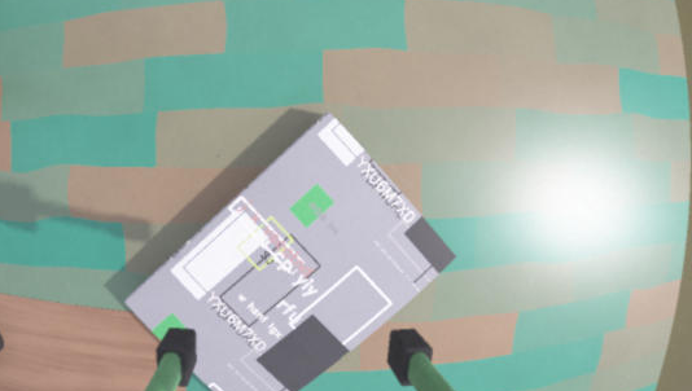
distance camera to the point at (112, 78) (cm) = 24.4
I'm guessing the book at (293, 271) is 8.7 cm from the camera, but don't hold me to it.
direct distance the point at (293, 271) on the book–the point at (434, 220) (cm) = 9.9
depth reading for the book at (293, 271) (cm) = 24.7
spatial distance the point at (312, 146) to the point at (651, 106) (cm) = 29
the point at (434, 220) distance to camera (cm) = 28
